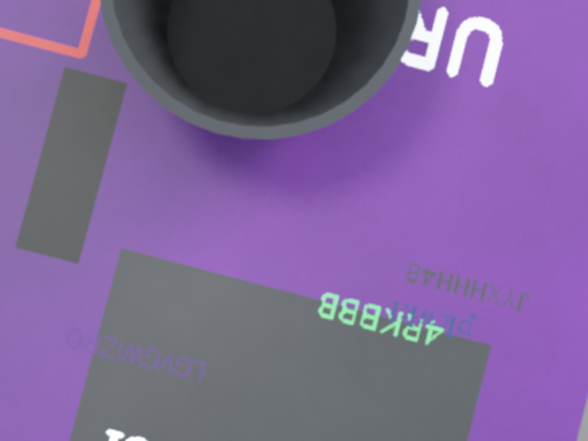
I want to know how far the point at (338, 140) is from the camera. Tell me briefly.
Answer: Somewhere near 507 mm.
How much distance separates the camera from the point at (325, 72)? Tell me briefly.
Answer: 502 mm, roughly.
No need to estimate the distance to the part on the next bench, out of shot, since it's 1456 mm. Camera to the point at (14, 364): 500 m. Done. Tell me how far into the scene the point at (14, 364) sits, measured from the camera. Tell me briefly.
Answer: 500 m can't be right. It looks like about 500 mm.
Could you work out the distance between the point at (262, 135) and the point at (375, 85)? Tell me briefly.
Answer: roughly 29 mm
